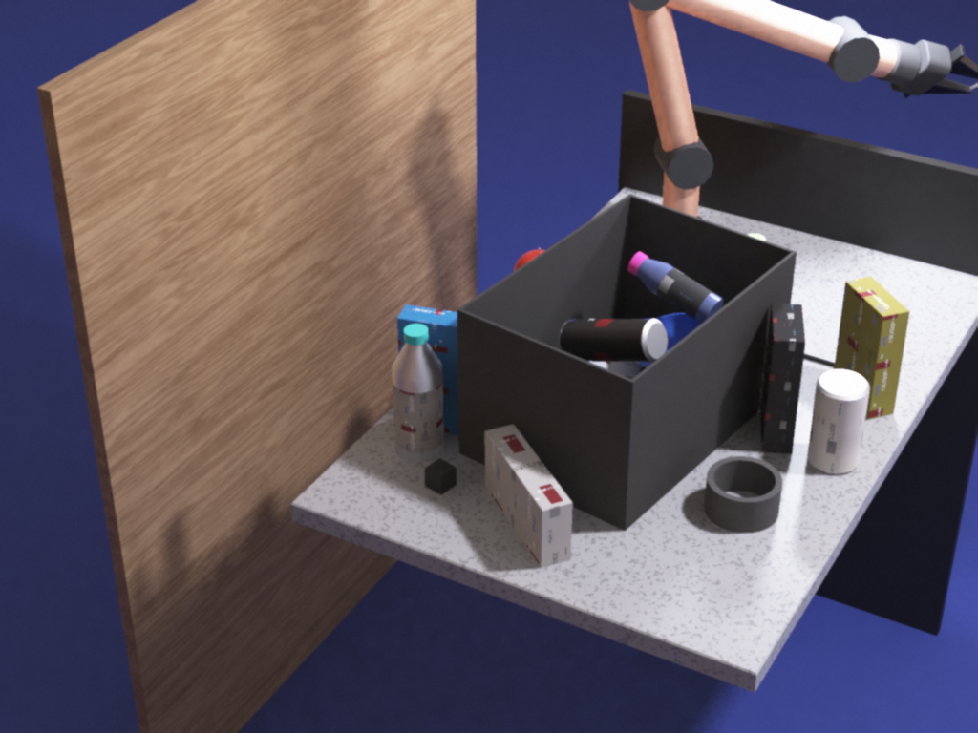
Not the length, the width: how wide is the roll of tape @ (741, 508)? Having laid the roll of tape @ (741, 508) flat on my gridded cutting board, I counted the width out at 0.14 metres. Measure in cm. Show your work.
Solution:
Real span = 14.0 cm (your figure)
So the width is 14.0 cm.
